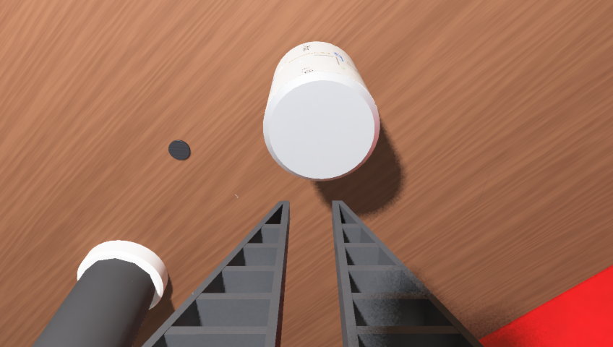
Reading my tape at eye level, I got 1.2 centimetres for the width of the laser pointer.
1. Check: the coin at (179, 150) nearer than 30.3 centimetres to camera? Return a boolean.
False
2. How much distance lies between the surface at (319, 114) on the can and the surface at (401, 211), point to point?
Roughly 20.2 centimetres.
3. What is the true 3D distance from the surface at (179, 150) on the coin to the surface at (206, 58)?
The distance is about 9 centimetres.
